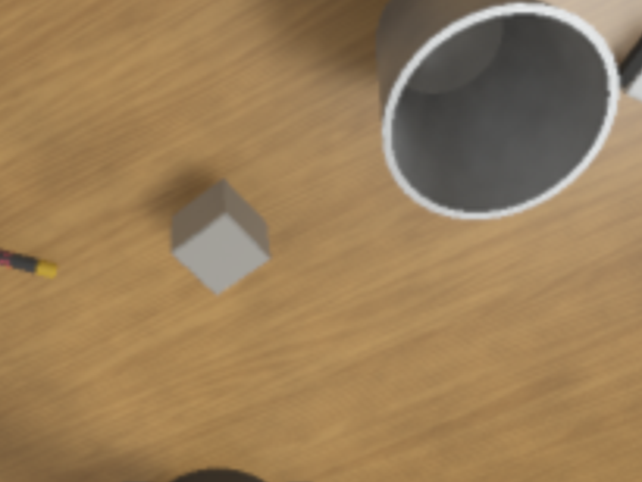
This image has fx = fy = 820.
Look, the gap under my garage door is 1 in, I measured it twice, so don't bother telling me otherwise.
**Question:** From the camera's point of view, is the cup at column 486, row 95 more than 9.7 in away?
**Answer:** Yes

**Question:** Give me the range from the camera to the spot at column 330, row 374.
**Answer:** Roughly 19.7 in

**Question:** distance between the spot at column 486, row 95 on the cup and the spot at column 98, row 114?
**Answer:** Roughly 7.1 in

